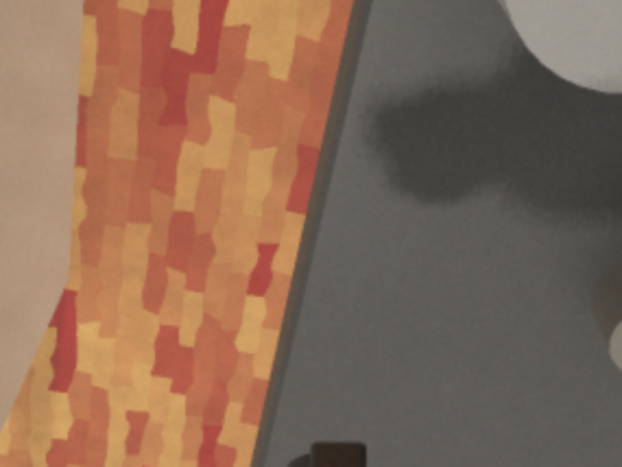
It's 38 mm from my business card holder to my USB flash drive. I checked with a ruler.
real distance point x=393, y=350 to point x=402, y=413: 27 mm.
